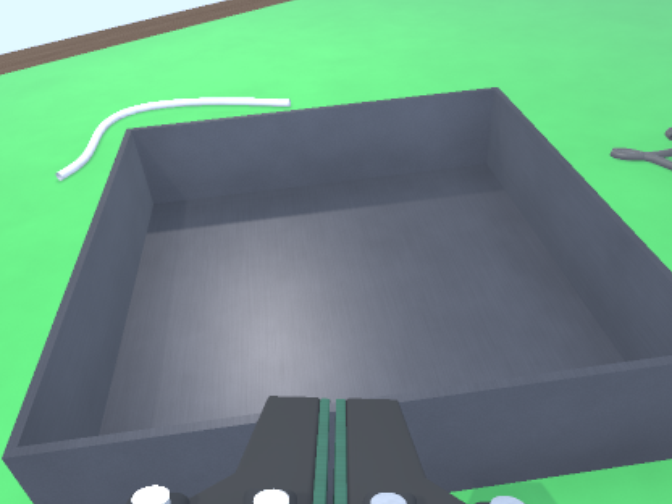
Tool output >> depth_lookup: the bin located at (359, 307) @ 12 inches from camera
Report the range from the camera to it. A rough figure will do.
12 inches

